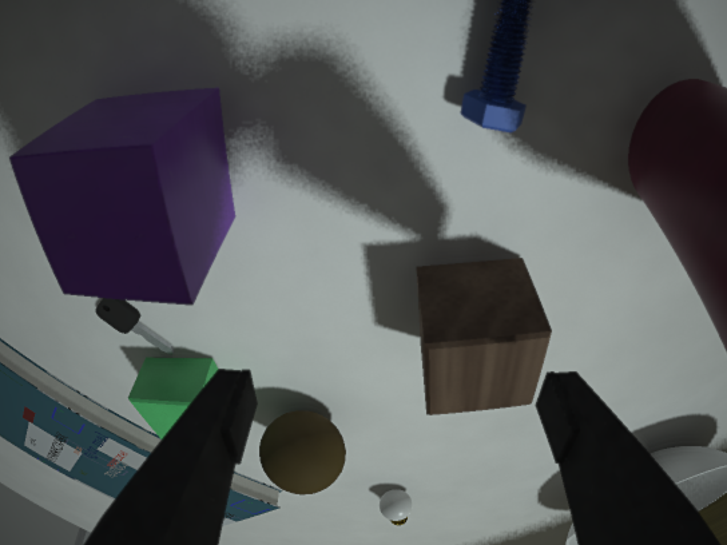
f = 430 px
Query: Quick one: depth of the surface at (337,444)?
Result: Around 19.2 cm.
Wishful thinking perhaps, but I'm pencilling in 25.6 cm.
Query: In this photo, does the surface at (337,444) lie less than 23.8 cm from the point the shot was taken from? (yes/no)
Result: Yes.
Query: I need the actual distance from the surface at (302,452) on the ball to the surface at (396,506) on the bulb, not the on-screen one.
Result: Around 11.9 cm.
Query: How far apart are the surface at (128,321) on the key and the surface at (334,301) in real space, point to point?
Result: Around 9.4 cm.
